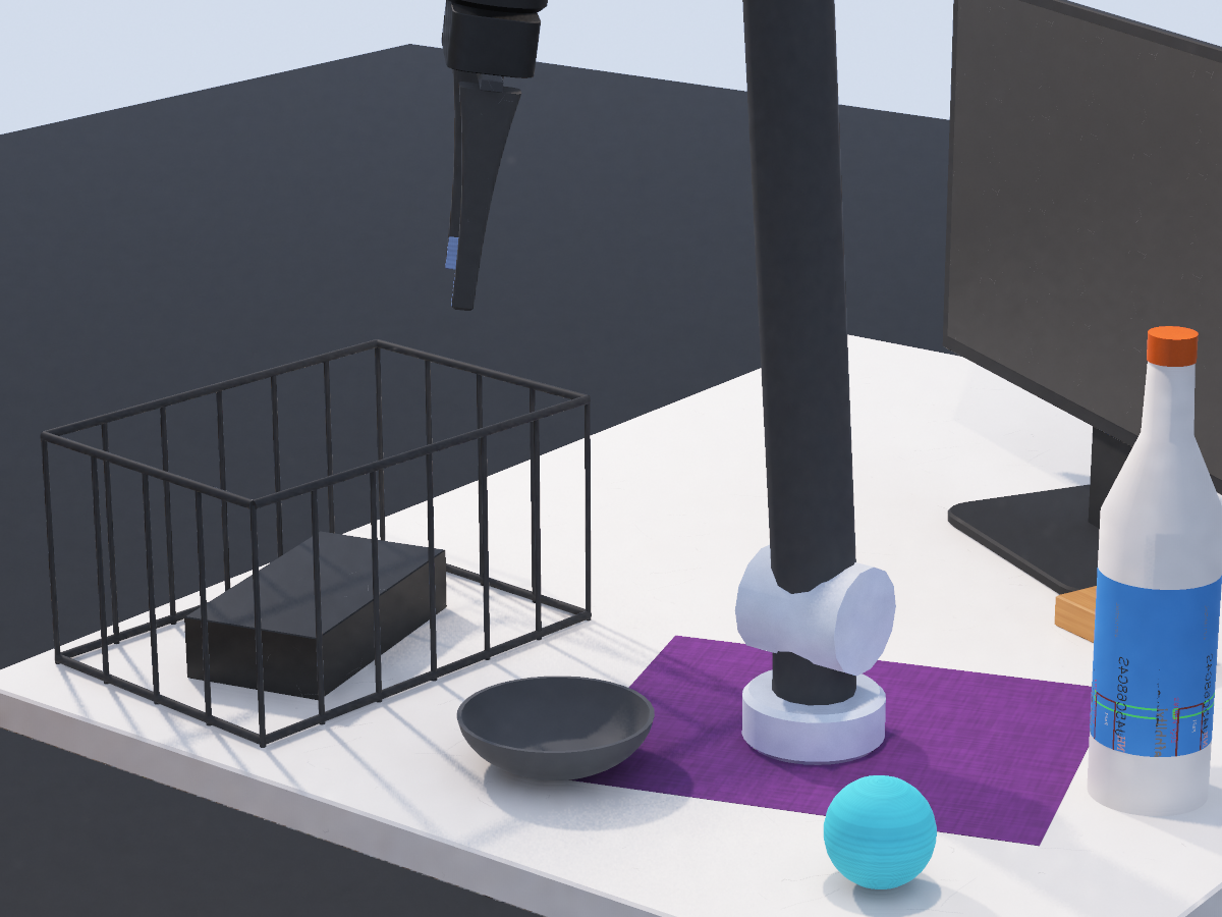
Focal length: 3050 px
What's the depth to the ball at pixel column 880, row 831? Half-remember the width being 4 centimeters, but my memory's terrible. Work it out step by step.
True span ≈ 6.6 cm
Edges: (823, 832), (936, 832)
Apparent span = 936 - 823 = 113 px
Distance from the camera = focal length * true span / apparent span = 3050 * 6.6 / 113 = 178.1 cm
